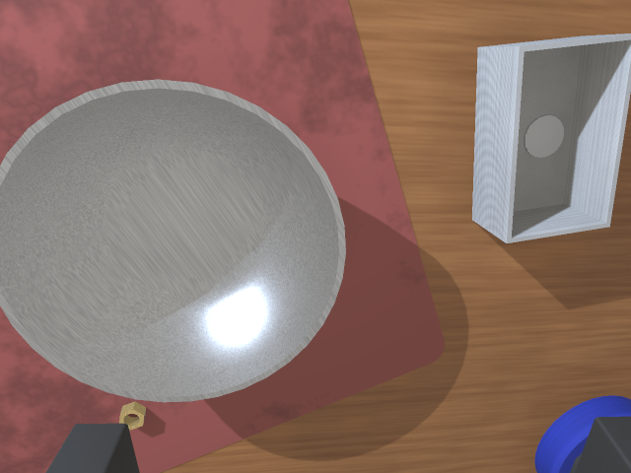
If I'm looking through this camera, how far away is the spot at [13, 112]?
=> 20.4cm
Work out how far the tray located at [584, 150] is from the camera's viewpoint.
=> 24.2cm
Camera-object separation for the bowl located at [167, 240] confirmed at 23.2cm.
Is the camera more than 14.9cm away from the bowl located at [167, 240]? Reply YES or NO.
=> YES
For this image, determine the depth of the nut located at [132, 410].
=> 26.1cm
